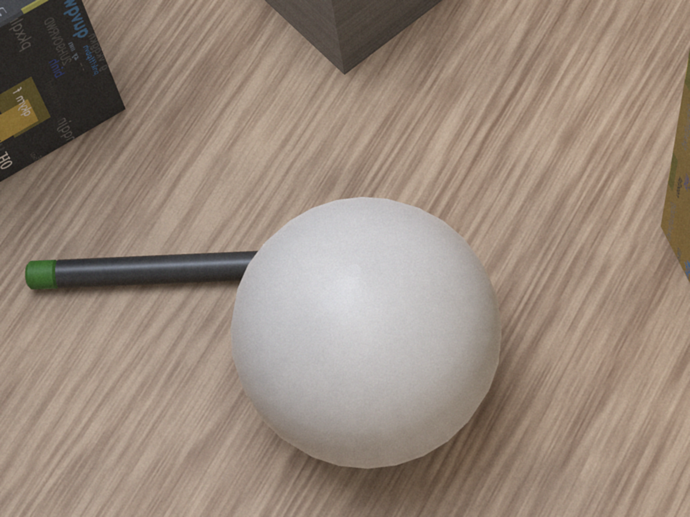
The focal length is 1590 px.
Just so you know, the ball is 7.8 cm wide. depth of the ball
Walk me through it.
True span ≈ 7.8 cm (from the question)
Opposite edges: (232, 319), (499, 346)
Span in pixels = √((499 - 232)² + (346 - 319)²) = 268 px
Distance = focal length × true span / span in pixels = 1590 × 7.8 / 268 = 46.3 cm
